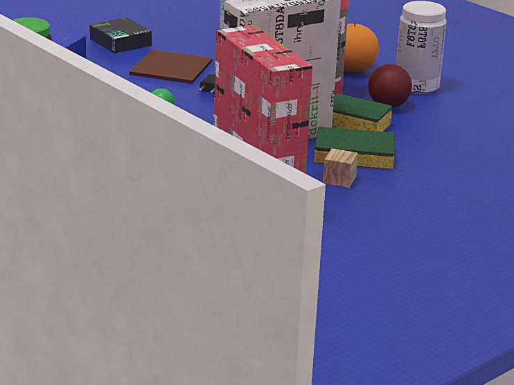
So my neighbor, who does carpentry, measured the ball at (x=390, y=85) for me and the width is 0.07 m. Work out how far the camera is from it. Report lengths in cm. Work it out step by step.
Physical size ~ 7.0 cm (as stated)
Edges: (369, 78), (411, 91)
Size in the image = sqrt((411 - 369)**2 + (91 - 78)**2) = 44 px
Focal length ~ 1280 px
Distance = focal length * physical size / size in the image = 1280 * 7.0 / 44 = 203.6 cm
